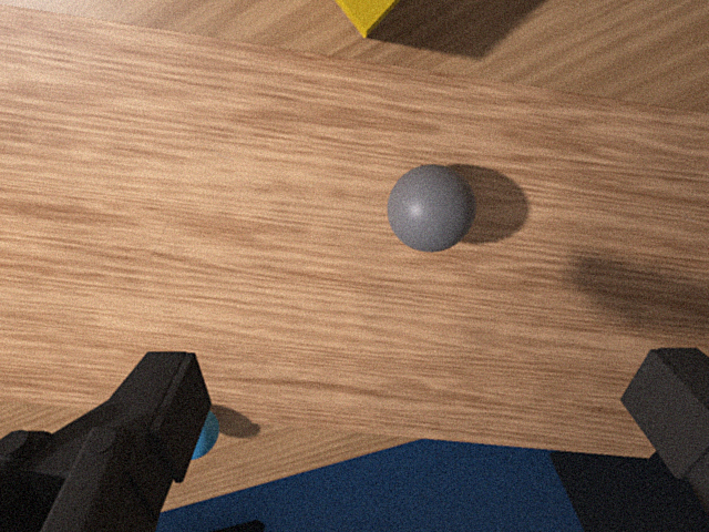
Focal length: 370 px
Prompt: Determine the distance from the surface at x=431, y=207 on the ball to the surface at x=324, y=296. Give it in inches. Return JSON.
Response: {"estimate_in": 4.4}

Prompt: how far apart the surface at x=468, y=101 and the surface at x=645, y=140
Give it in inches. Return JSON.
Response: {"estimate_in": 4}

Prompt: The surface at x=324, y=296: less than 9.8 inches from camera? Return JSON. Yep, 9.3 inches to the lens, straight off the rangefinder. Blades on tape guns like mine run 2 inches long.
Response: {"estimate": true}

